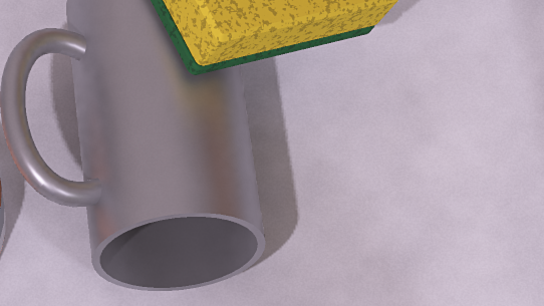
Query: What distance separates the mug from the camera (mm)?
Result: around 883 mm
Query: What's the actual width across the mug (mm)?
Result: around 119 mm
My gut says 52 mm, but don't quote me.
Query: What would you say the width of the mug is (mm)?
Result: around 119 mm
